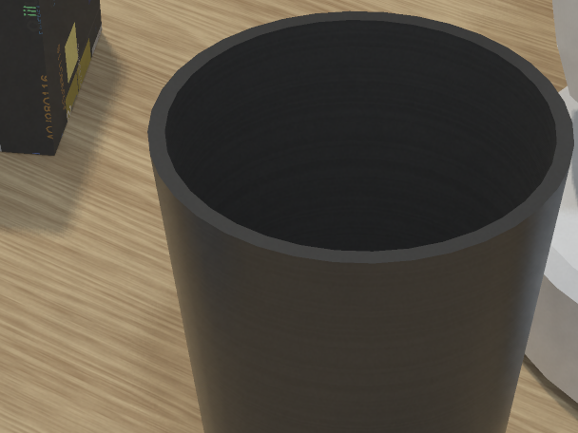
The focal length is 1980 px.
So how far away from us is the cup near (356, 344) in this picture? Roughly 32.9 centimeters from the viewpoint.
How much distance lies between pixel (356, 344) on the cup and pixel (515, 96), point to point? It's about 6.1 centimeters.
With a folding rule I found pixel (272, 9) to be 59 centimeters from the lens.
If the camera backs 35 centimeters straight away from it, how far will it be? That would be 94 centimeters.
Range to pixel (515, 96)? The camera is 37.2 centimeters from pixel (515, 96).
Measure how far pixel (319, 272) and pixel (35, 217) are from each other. 19.8 centimeters
